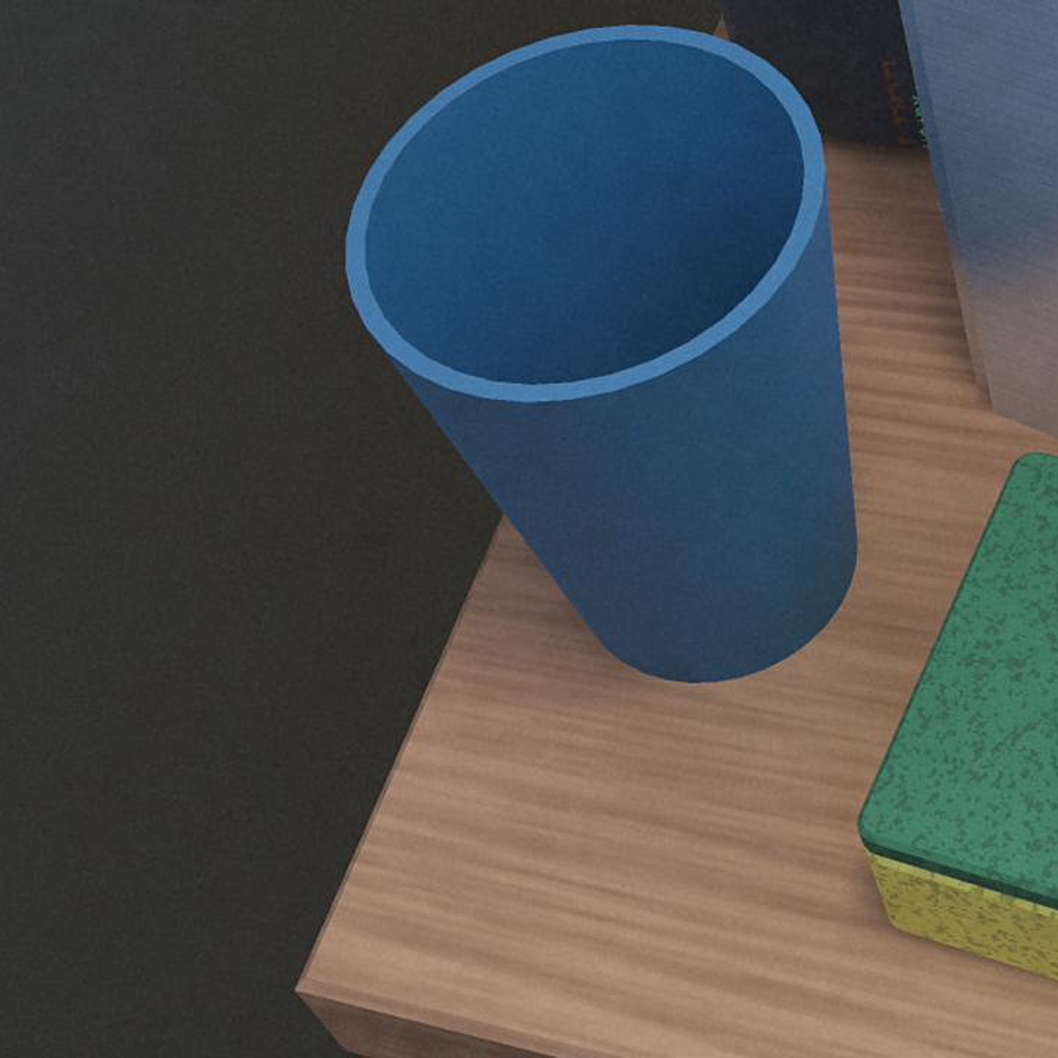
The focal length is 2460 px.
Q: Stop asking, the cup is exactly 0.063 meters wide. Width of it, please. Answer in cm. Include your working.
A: Real span ≈ 6.3 cm (your figure)
Answer: 6.3 cm
